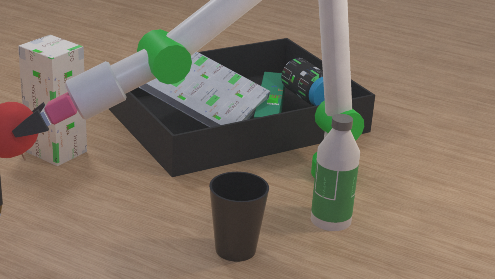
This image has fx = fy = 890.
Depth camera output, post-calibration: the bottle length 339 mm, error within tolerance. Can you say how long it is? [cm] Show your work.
True size ≈ 33.9 cm (as stated)
Answer: 33.9 cm
